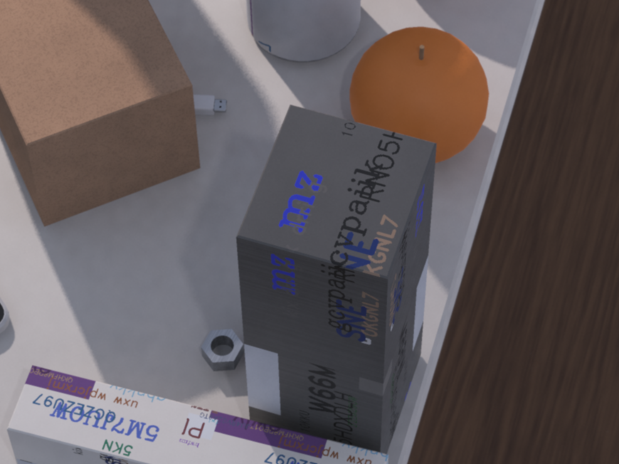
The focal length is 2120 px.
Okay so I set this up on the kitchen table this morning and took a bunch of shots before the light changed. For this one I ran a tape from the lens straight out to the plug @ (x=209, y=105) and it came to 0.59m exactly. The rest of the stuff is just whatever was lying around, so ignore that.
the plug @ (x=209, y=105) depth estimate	0.59m.
